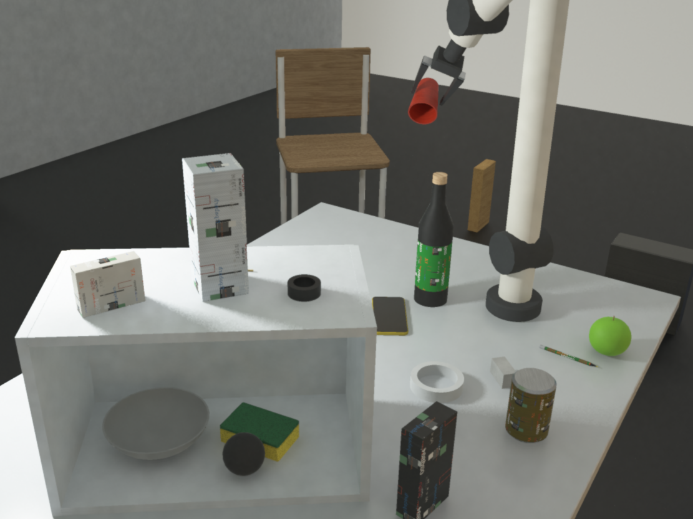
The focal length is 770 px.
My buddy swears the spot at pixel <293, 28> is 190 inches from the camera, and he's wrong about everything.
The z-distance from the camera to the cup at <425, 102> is 73 inches.
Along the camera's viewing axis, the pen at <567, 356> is 61 inches out.
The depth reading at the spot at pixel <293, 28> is 240 inches.
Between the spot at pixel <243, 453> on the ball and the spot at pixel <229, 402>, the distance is 8 inches.
